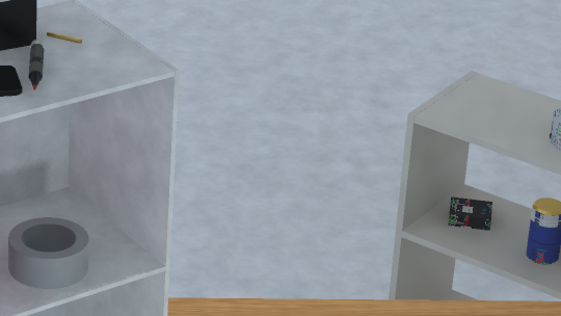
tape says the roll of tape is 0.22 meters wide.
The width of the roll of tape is 0.22 meters.
